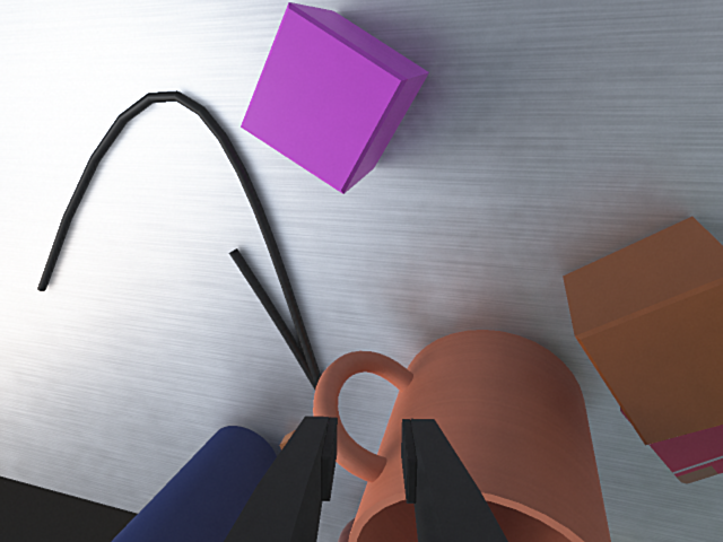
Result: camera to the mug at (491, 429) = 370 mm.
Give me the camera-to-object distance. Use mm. Depth: 370 mm.
